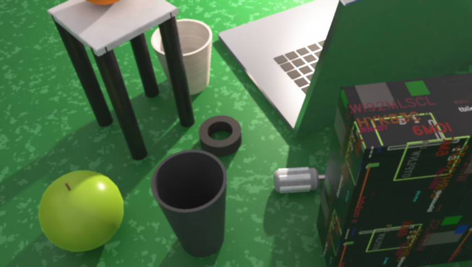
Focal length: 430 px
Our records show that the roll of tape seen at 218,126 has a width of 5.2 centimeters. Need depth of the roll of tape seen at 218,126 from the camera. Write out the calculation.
Actual size = 5.2 cm (given)
Opposite edges: (199, 139), (241, 132)
Size in pixels = √((241 − 199)² + (139 − 132)²) = 43 px
Distance = focal length × actual size / size in pixels = 430 × 5.2 / 43 = 52.0 cm
